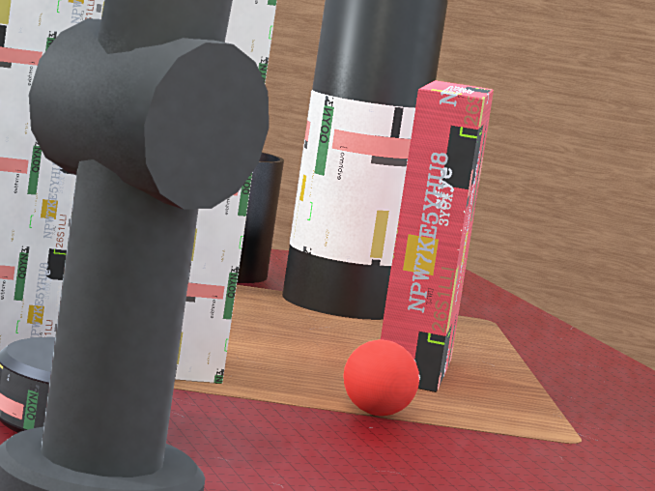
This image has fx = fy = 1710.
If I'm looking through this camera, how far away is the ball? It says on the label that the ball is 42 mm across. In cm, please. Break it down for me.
Actual size = 4.2 cm (from the question)
Edges: (344, 377), (418, 377)
Size in pixels = 418 − 344 = 74 px
Distance = focal length × actual size / size in pixels = 1710 × 4.2 / 74 = 97.1 cm
